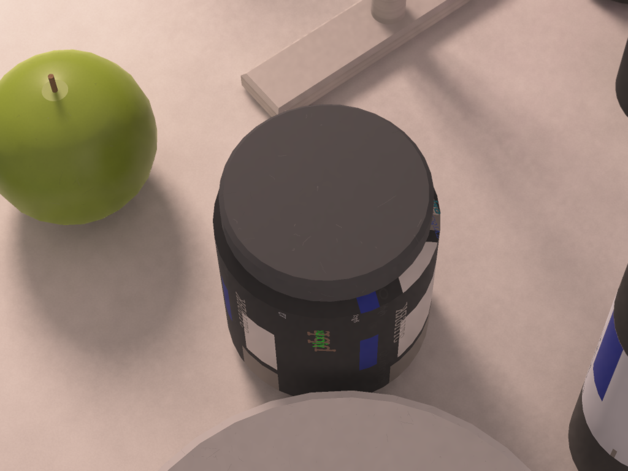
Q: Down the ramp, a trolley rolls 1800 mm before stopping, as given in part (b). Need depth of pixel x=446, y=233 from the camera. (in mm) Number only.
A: 653
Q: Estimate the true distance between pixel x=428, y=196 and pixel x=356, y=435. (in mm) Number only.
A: 108
